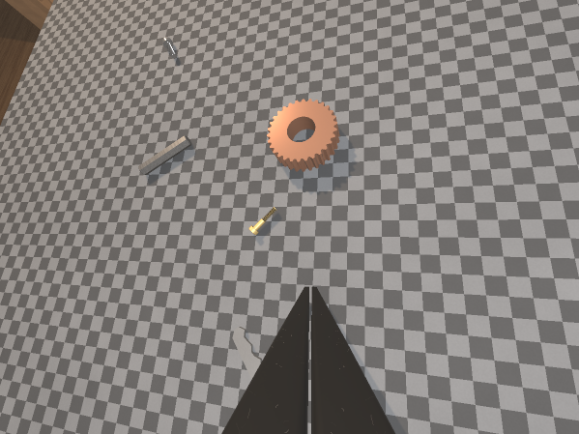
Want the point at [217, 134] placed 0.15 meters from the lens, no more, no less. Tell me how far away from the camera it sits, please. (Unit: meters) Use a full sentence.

Relative to the camera, the point at [217, 134] sits at a depth of 0.189 meters.

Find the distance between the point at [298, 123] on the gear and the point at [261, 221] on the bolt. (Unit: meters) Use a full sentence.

The Euclidean distance from the point at [298, 123] on the gear to the point at [261, 221] on the bolt measures 0.062 meters.

